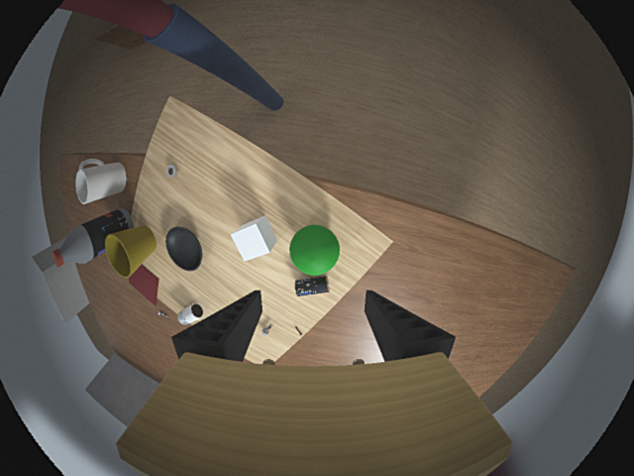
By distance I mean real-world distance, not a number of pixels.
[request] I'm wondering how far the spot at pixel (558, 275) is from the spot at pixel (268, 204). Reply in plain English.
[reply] It's about 69.9 centimetres.
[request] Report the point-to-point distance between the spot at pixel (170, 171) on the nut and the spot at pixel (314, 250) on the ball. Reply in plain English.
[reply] Close to 27.4 centimetres.
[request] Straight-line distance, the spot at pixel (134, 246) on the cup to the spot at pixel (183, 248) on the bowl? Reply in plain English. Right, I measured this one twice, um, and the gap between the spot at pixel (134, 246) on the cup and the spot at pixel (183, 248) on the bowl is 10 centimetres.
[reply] It's 10 centimetres, as stated.
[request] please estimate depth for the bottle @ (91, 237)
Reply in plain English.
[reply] The camera is 24 centimetres from the bottle @ (91, 237).
